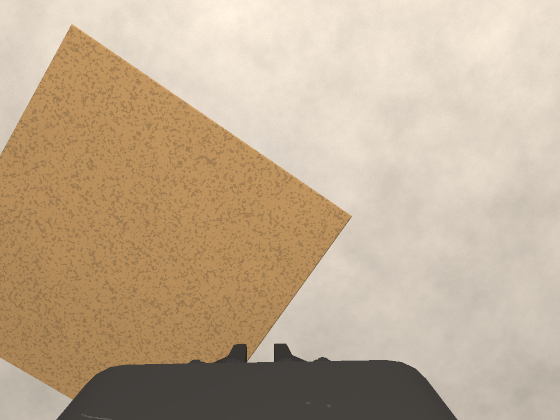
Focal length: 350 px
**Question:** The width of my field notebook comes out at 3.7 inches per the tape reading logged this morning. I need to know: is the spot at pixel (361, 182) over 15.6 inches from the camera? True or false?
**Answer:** False

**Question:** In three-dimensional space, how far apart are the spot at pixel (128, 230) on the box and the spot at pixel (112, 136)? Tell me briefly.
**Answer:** About 2.3 inches, straight-line.

